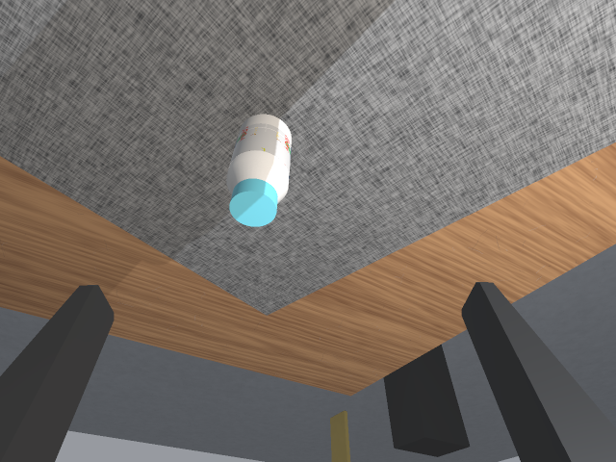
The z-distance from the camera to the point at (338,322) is 19.2 inches.
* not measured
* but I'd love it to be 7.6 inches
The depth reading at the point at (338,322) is 19.2 inches.
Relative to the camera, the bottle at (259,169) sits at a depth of 9.1 inches.
